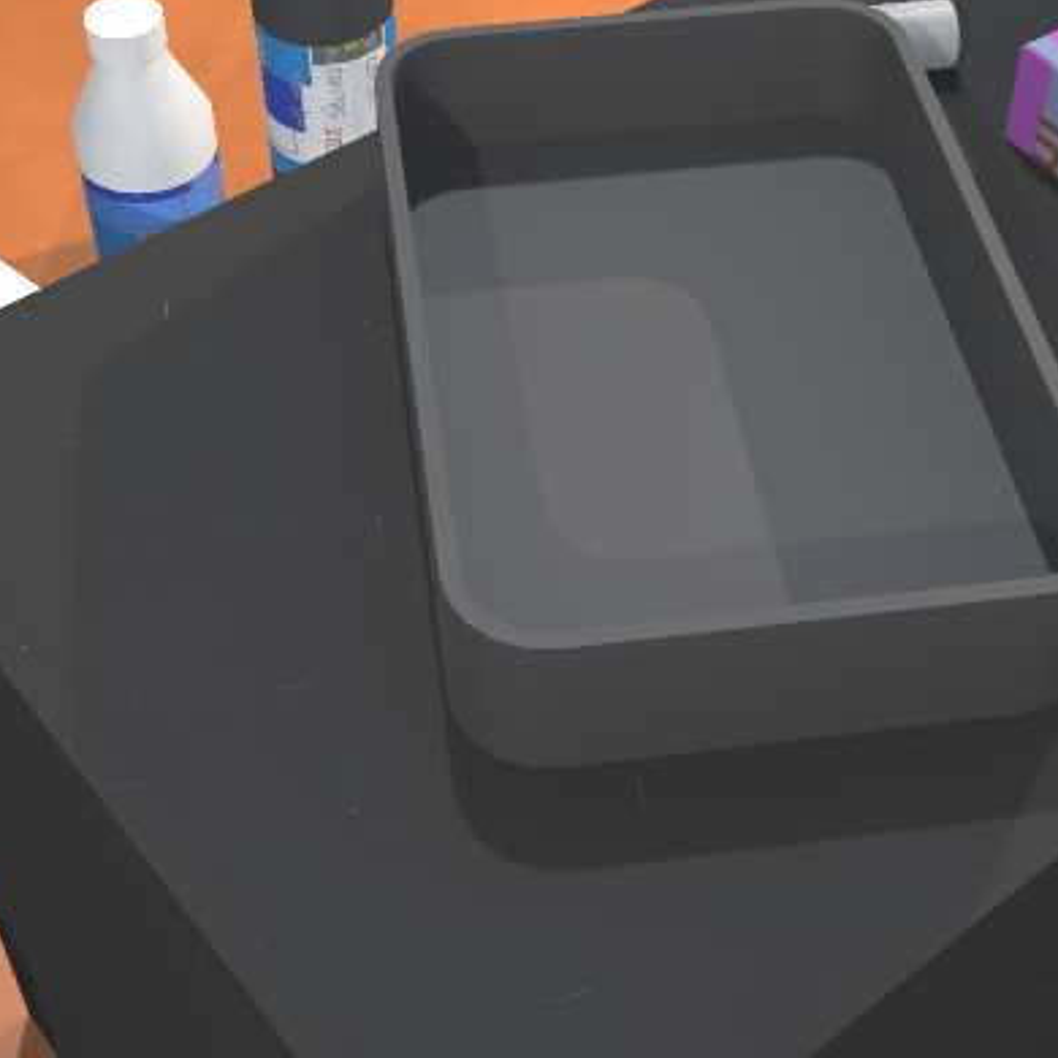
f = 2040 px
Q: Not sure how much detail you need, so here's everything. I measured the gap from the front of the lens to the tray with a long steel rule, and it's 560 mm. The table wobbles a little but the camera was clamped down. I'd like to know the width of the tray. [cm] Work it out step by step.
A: Depth = 56.0 cm (given)
Endpoints: (411, 409), (1044, 334)
Size in pixels = √((1044 - 411)² + (409 - 334)²) = 637 px
True size = depth × size in pixels / focal length = 56.0 × 637 / 2040 = 17.5 cm
